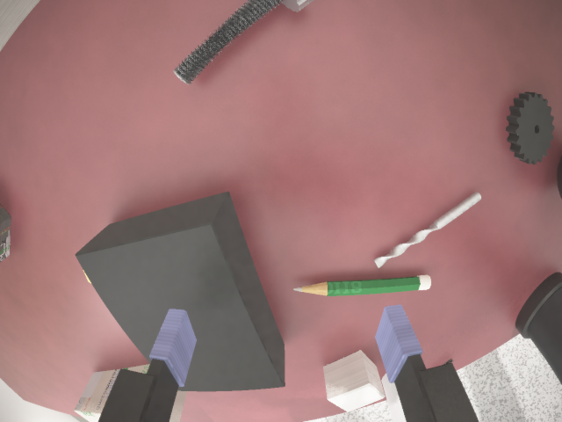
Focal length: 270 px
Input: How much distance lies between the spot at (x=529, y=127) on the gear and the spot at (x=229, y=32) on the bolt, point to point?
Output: My estimate is 0.196 m.
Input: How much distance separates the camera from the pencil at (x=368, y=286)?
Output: It's about 0.167 m away.
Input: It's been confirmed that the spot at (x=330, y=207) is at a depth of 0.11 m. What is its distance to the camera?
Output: 0.11 m from the camera.
